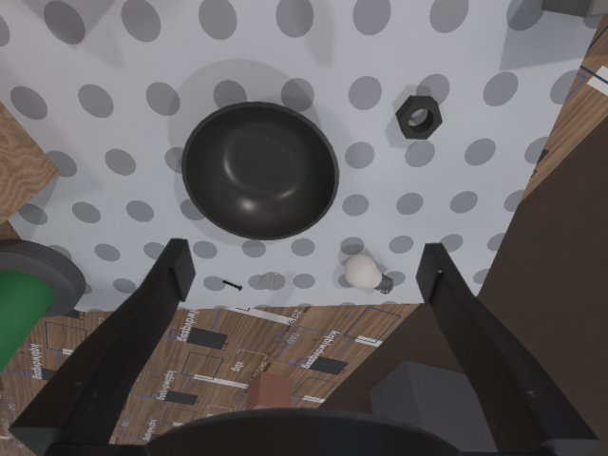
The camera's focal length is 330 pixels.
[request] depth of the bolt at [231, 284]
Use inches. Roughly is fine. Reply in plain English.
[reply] The z-distance from the camera to the bolt at [231, 284] is 13 inches.
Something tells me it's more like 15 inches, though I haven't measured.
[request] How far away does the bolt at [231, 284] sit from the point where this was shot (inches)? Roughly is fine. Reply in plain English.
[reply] Along the camera's viewing axis, the bolt at [231, 284] is 13 inches out.
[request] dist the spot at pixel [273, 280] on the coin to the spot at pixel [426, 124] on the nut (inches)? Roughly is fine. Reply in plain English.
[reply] The Euclidean distance from the spot at pixel [273, 280] on the coin to the spot at pixel [426, 124] on the nut measures 8 inches.
